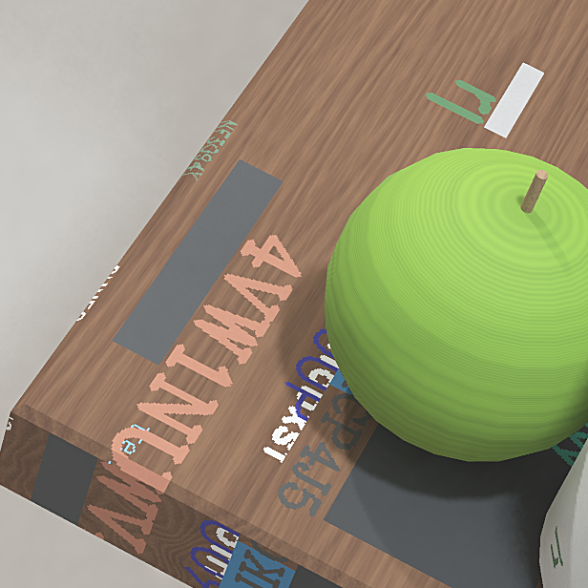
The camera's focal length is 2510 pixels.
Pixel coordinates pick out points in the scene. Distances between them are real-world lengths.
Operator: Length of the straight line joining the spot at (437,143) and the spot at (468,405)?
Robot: 11.4 cm
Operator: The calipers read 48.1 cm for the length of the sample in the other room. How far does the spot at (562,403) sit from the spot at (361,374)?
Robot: 4.1 cm
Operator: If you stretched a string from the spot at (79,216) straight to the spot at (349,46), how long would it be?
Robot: 89.8 cm
